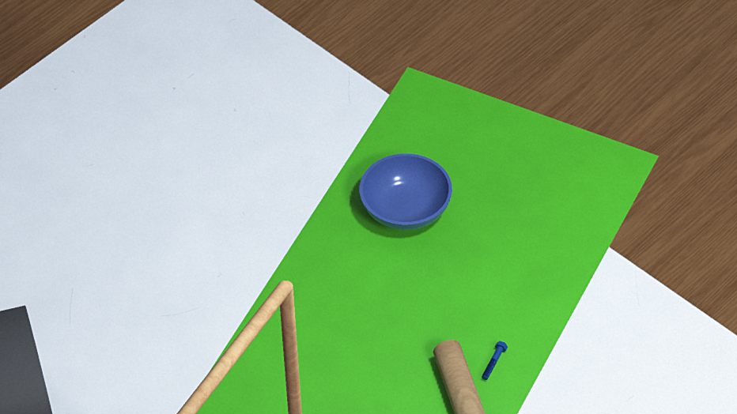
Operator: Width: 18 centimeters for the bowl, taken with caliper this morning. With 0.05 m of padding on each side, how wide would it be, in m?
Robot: 0.28 m
